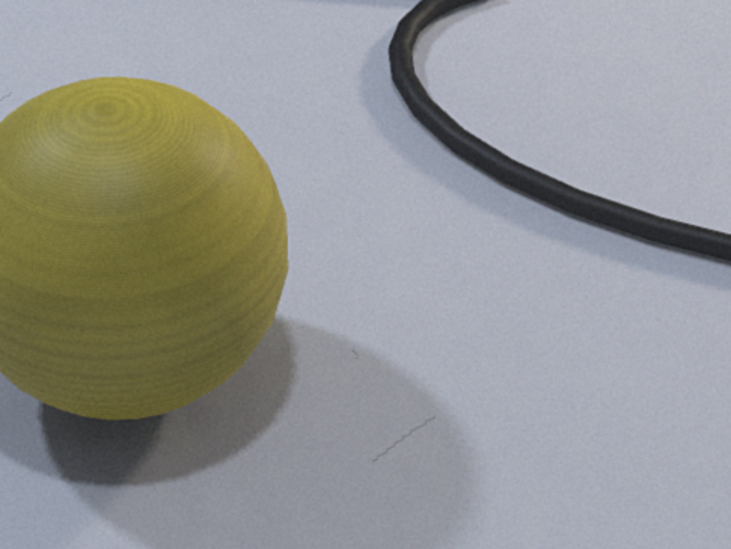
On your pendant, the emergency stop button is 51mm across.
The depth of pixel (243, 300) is 488mm.
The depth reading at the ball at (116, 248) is 473mm.
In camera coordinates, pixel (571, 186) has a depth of 576mm.
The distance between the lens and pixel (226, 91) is 615mm.
